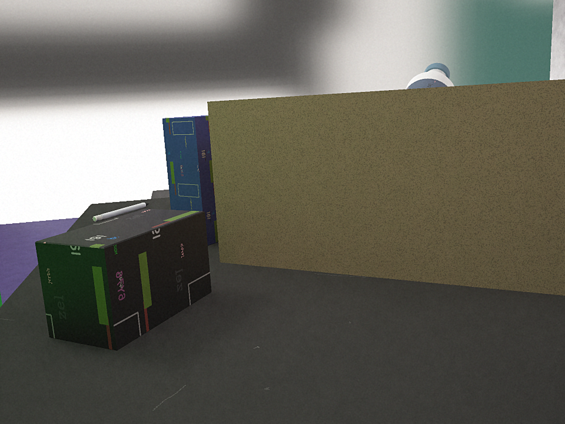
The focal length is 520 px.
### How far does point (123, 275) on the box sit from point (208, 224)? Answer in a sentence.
In the real scene, point (123, 275) on the box and point (208, 224) are separated by 0.268 meters, point to point.

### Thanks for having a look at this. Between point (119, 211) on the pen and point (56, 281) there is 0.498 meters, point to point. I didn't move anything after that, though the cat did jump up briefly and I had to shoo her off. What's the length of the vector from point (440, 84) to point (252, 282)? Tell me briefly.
The 3D distance between point (440, 84) and point (252, 282) comes to 0.282 meters.

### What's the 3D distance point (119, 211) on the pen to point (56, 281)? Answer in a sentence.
The Euclidean distance from point (119, 211) on the pen to point (56, 281) measures 0.498 meters.

